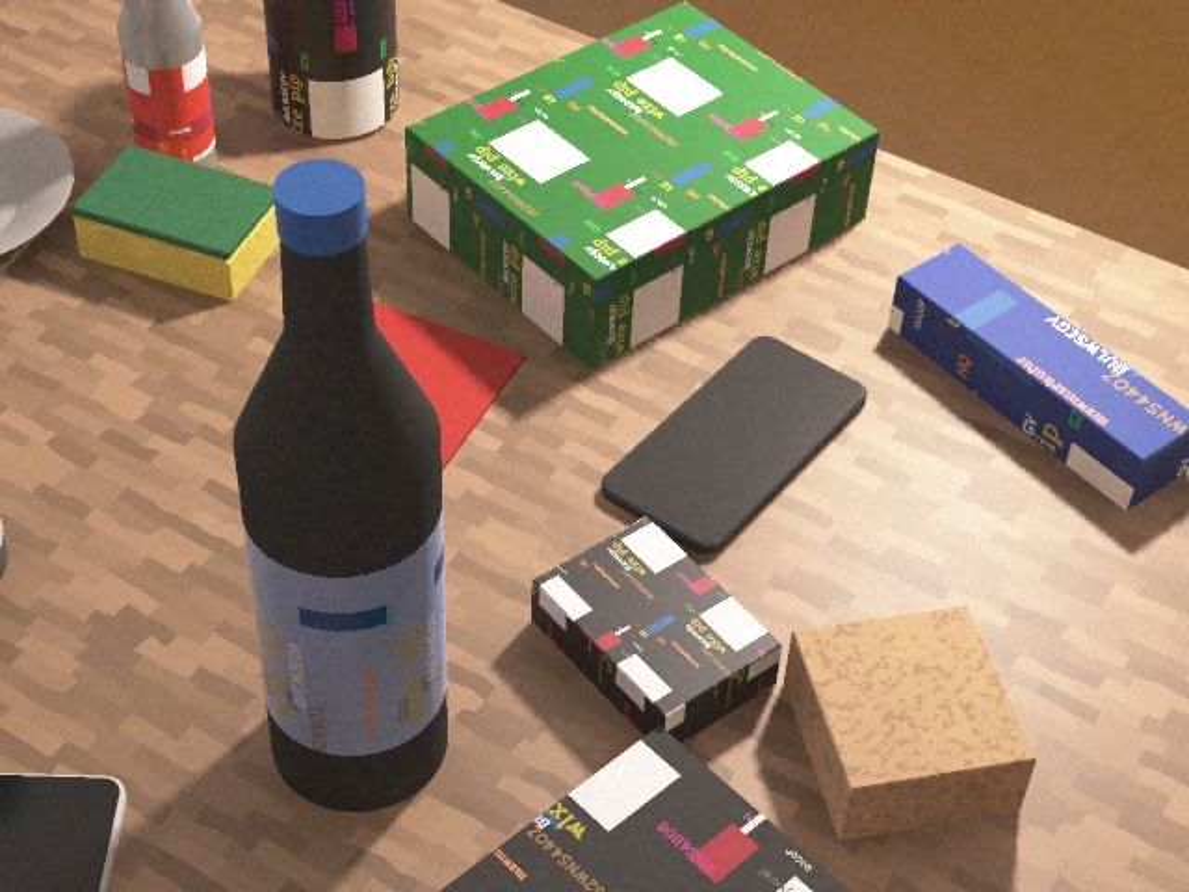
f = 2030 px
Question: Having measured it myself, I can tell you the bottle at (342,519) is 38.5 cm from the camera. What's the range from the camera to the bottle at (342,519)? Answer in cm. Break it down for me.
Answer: Depth ≈ 38.5 cm (from the question)
There's nothing to calculate: the depth is 38.5 cm.
